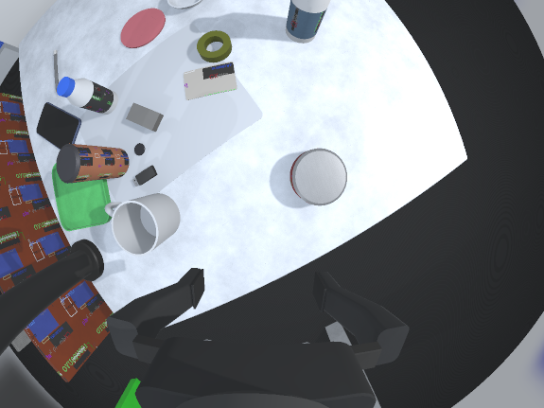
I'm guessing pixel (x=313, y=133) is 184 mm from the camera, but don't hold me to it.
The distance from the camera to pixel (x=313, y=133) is 348 mm.
